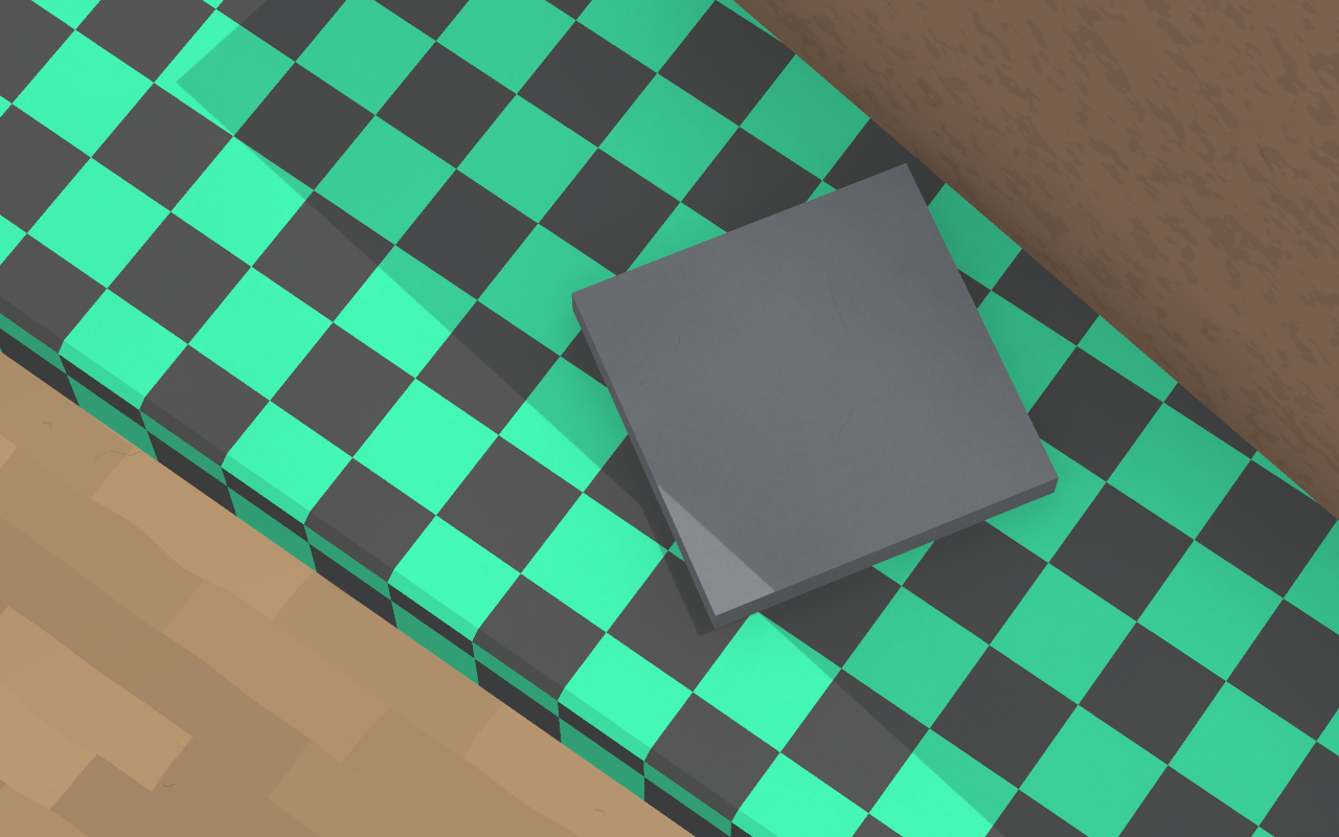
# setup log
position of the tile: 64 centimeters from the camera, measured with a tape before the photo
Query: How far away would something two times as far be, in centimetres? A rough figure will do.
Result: 128 centimeters
